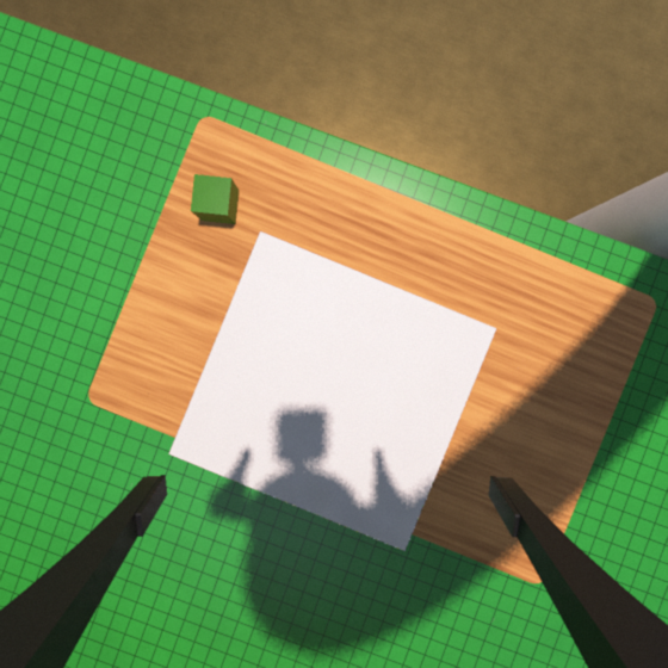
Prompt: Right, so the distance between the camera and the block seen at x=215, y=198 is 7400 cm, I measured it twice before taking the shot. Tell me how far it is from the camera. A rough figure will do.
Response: About 36 cm, going by the photo. Is 7400 cm a typo?

